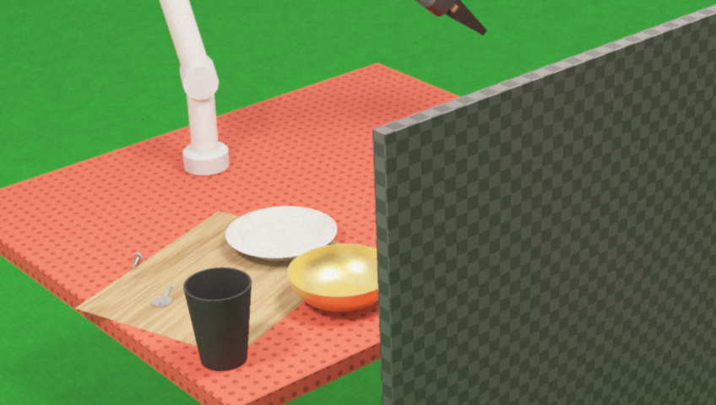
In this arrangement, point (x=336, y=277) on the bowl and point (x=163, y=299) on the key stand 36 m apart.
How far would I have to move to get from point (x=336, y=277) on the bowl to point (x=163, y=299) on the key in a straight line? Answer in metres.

That 36 m doesn't fit this picture. I'd estimate 0.25 m.

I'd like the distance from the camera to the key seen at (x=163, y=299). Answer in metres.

2.22 m from the camera.

